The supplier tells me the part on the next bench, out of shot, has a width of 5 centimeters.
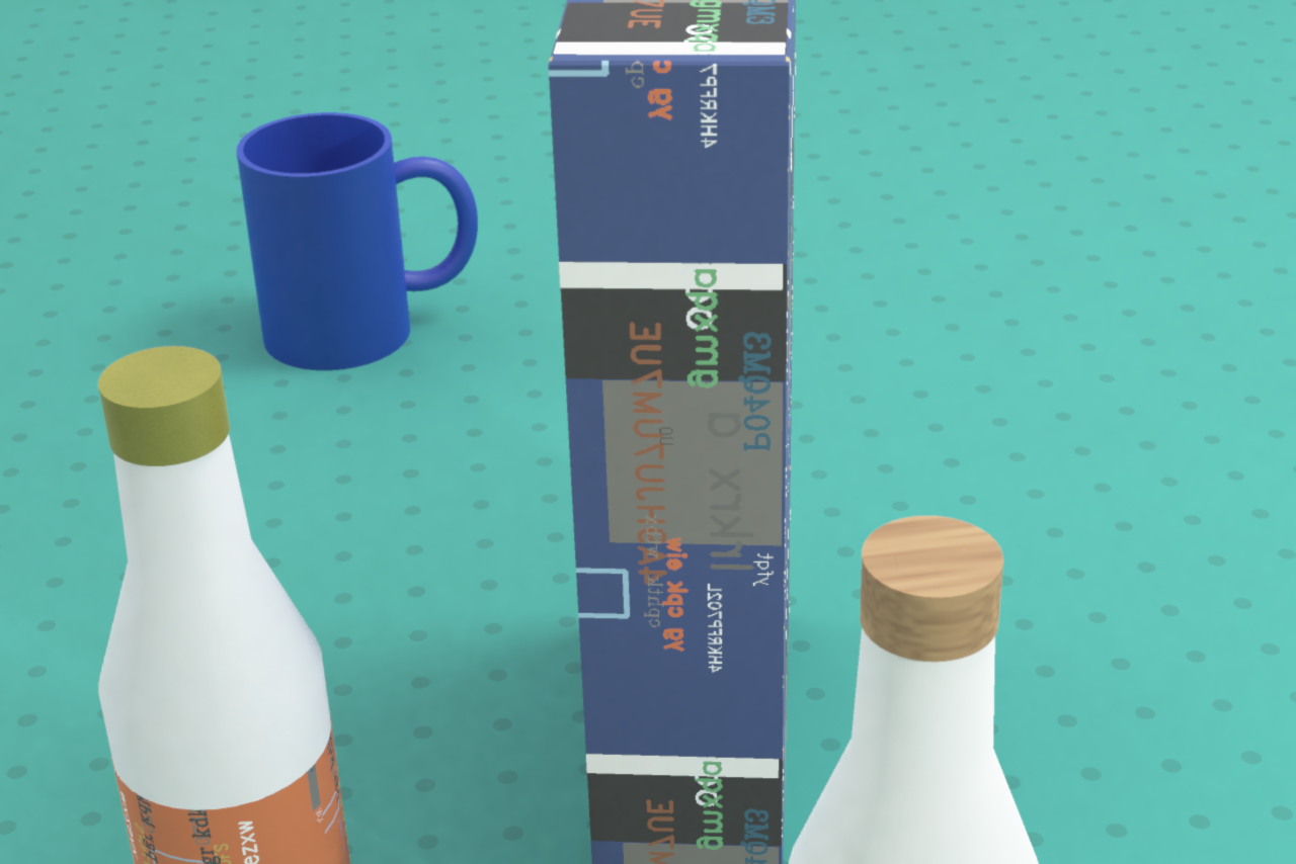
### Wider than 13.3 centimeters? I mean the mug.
no

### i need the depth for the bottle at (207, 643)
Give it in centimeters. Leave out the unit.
54.2

